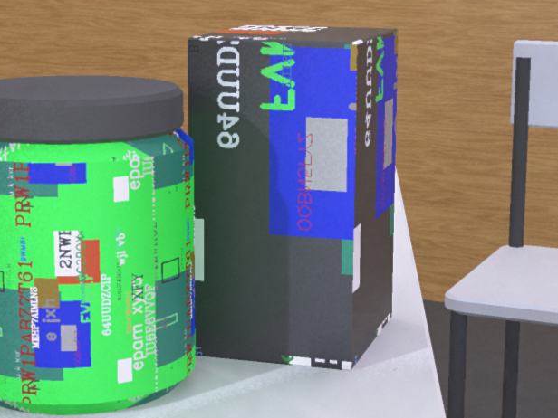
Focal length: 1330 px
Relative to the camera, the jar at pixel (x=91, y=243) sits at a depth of 44cm.
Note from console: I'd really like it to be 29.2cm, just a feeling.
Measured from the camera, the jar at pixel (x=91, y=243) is 44cm away.
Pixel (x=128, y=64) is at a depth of 411.7cm.
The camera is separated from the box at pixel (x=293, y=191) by 49.6cm.
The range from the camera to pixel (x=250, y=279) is 50.7cm.
